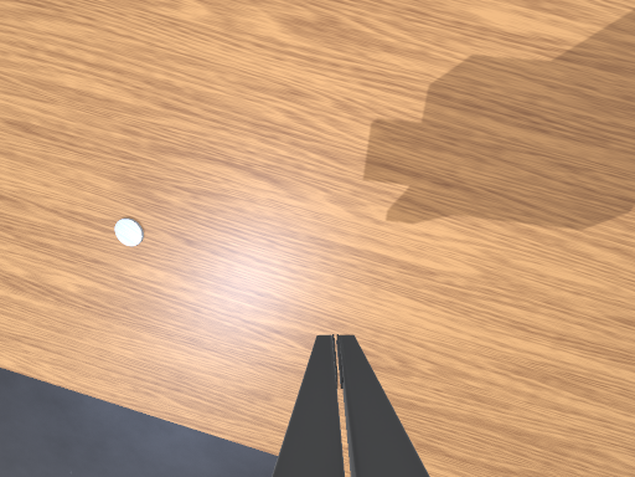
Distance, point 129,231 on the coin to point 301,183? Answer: ~0.115 metres.
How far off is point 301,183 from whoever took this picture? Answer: ~0.181 metres.
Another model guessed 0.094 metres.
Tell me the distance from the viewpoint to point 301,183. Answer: ~0.181 metres.
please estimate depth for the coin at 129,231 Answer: ~0.203 metres.
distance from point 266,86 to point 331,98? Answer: ~0.035 metres.
